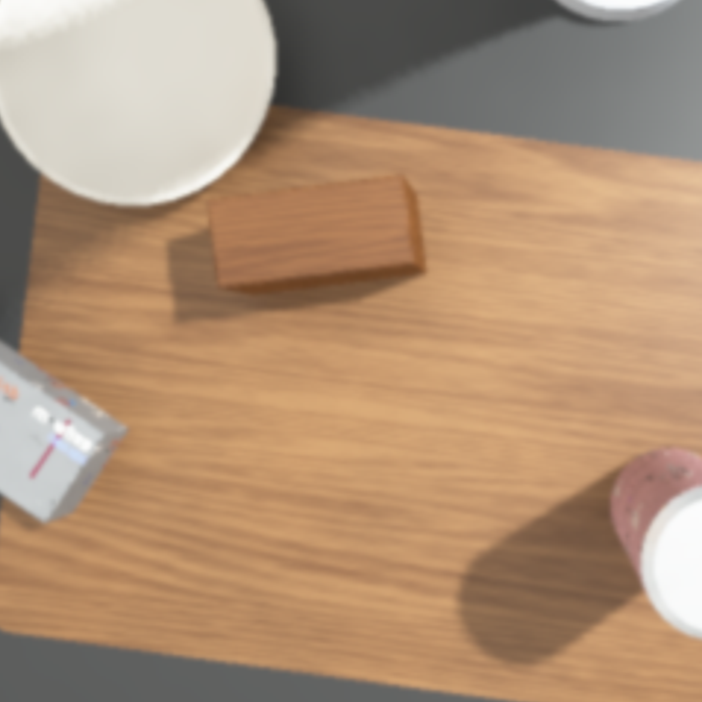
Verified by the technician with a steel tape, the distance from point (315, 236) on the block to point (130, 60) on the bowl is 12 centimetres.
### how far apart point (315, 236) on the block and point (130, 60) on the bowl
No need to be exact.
12 centimetres

